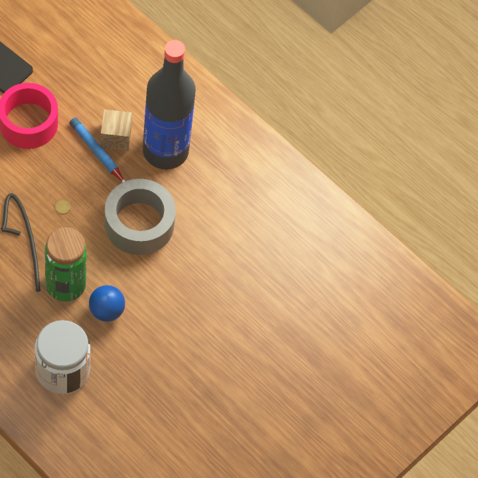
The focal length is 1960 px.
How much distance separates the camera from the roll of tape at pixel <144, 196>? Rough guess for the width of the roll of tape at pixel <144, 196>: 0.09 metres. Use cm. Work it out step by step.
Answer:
Real size ≈ 11.0 cm
Edge pixels: (105, 214), (174, 218)
Size in pixels = sqrt((174 - 105)^2 + (218 - 214)^2) = 69 px
Depth = focal length * real size / size in pixels = 1960 * 11.0 / 69 = 312.5 cm
